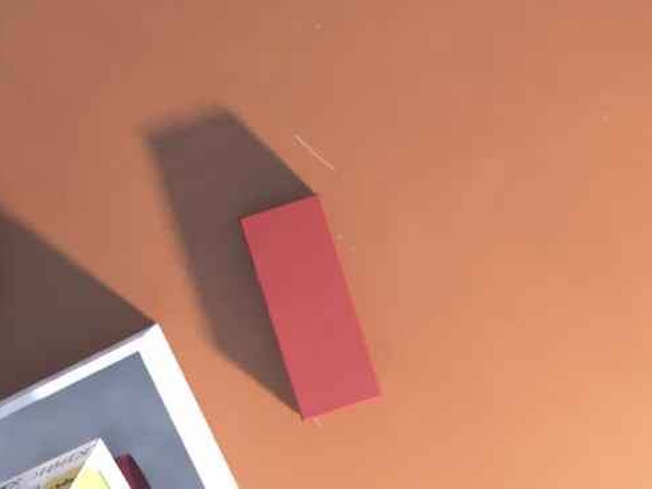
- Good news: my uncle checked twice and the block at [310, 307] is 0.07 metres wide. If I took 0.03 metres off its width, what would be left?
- 0.04 metres
